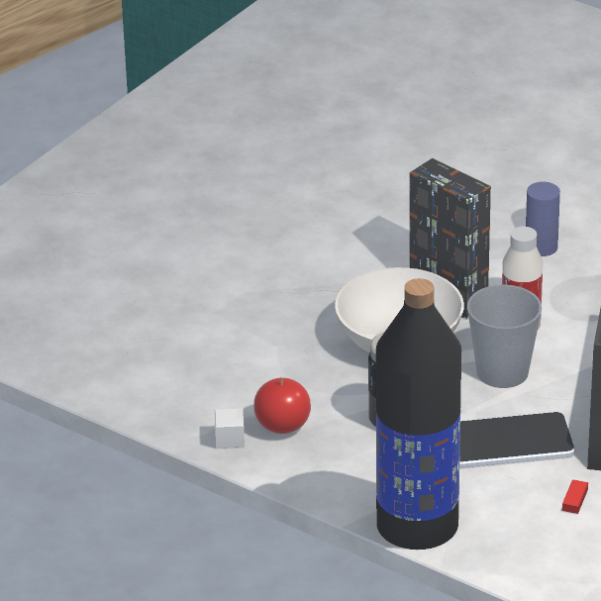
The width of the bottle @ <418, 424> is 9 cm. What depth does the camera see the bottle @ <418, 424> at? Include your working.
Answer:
Real span = 9.0 cm (as stated)
Opposite edges: (376, 413), (459, 413)
Span in pixels = 459 - 376 = 83 px
Focal length ≈ 3120 px
Depth = focal length · real span / span in pixels = 3120 · 9.0 / 83 = 338.3 cm
